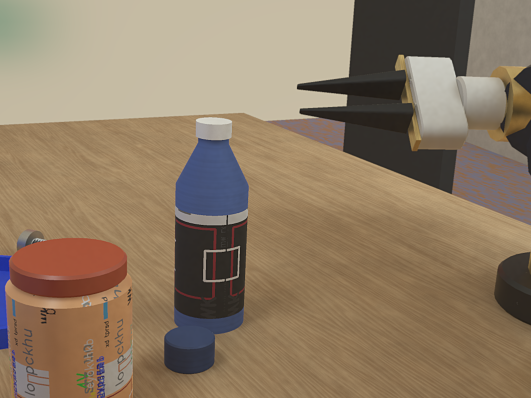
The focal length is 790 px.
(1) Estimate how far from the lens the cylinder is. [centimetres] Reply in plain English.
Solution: The depth is 61.3 cm.
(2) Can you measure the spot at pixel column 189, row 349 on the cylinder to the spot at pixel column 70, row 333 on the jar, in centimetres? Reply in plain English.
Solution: It comes to 12.6 cm.
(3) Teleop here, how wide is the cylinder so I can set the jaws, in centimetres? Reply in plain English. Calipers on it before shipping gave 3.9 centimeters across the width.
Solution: The stated value is 3.9 cm.
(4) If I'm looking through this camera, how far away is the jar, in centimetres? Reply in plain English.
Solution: The camera is 50.7 cm from the jar.
